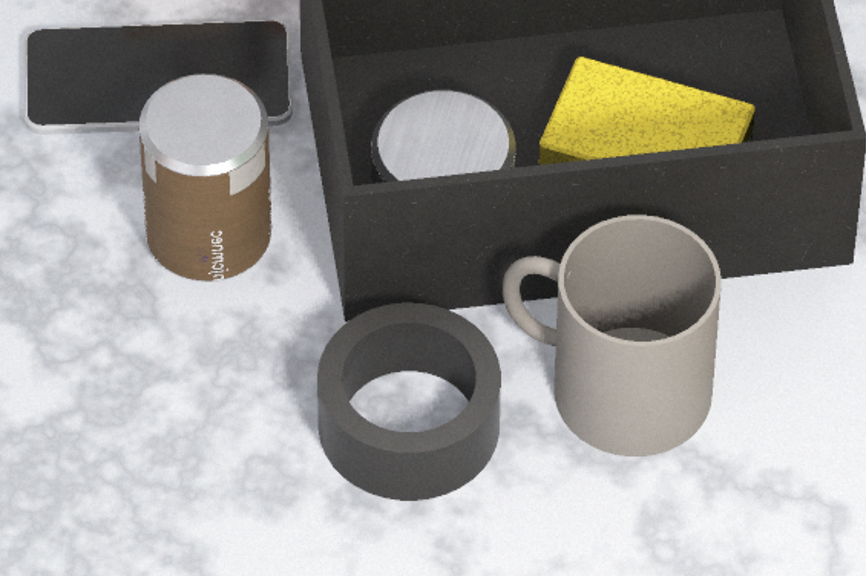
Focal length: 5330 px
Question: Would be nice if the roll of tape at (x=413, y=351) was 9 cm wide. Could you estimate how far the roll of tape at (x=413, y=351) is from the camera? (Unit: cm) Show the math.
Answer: True size: about 10.3 cm
Opposite edges: (318, 402), (500, 402)
Size in pixels = 500 - 318 = 182 px
Distance from the camera = focal length * true size / size in pixels = 5330 * 10.3 / 182 = 301.6 cm
